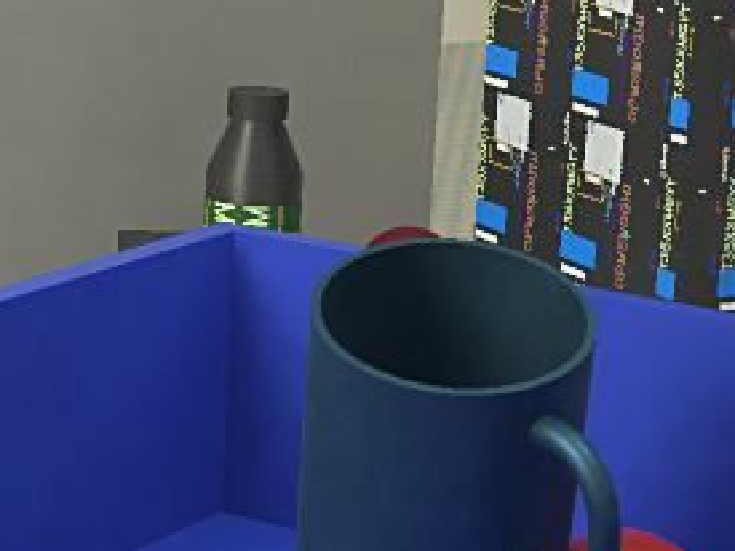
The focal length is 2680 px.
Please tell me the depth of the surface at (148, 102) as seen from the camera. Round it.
138 cm

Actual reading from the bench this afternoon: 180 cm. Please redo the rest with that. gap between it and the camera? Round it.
180 cm

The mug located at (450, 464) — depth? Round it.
106 cm

